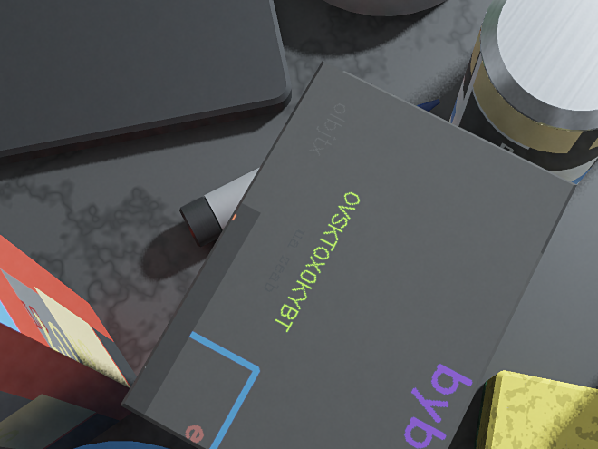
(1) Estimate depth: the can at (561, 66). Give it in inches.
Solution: 9.9
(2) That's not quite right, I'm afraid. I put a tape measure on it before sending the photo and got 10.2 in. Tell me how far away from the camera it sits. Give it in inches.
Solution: 10.2
